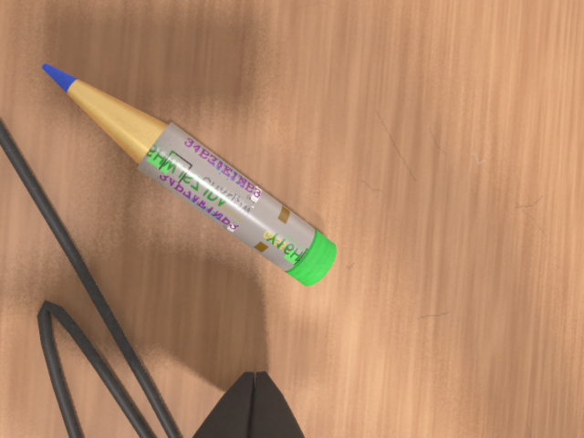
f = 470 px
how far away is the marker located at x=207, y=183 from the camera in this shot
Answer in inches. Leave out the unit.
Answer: 5.6
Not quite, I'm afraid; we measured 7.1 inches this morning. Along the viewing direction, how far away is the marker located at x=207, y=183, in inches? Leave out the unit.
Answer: 7.1
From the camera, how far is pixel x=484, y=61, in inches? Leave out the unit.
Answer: 9.6
